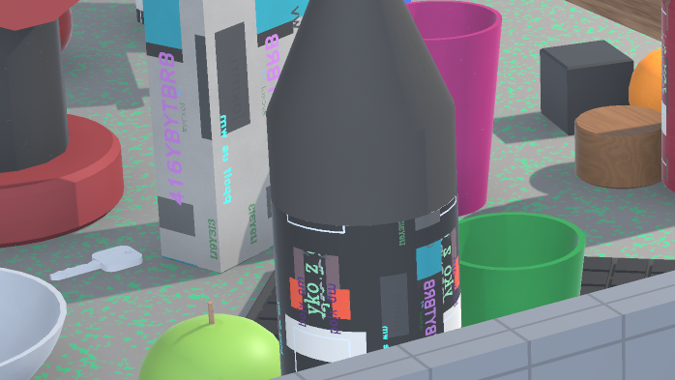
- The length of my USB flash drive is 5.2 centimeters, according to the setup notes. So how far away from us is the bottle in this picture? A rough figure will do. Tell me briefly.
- The bottle sits 87 centimeters from the camera.
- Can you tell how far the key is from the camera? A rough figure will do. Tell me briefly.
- The camera is separated from the key by 123 centimeters.
